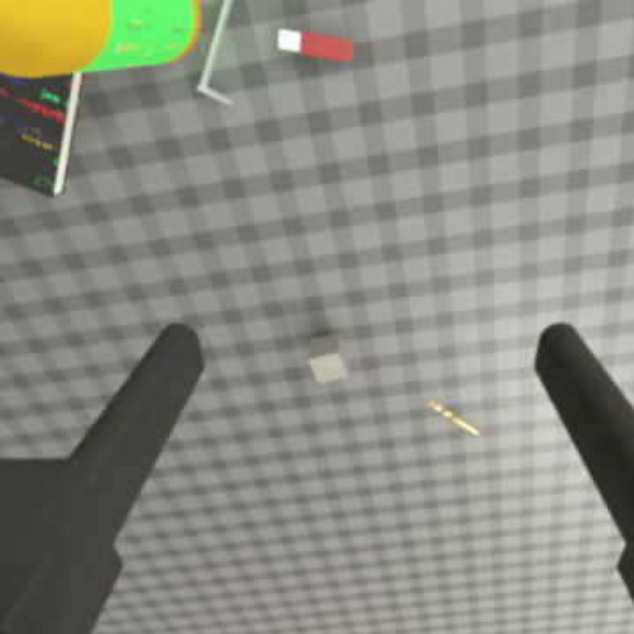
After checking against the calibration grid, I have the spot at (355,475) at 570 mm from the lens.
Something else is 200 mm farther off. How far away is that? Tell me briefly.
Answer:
Going by the figure you gave, it's 770 mm.
